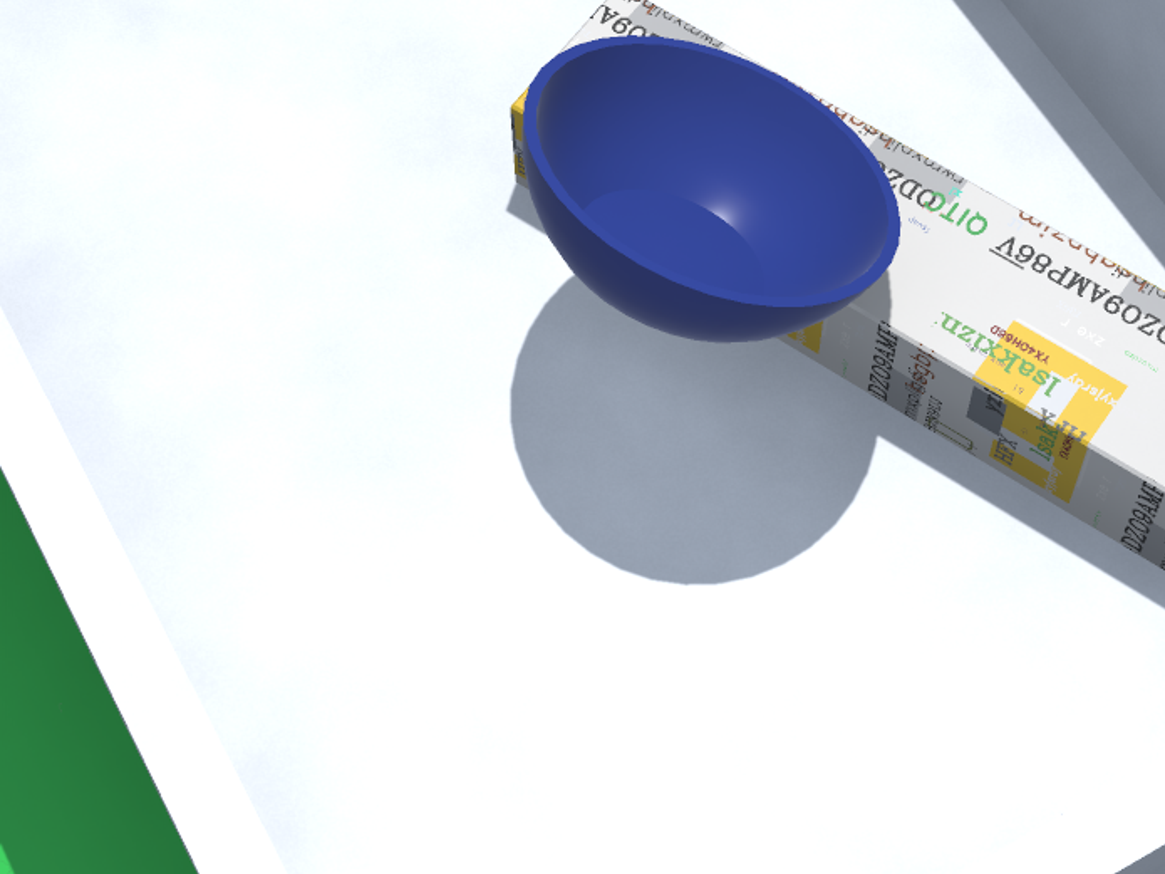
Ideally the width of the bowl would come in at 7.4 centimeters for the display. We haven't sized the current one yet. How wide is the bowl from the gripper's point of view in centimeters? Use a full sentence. Edge to edge, the bowl spans 8.6 centimeters.
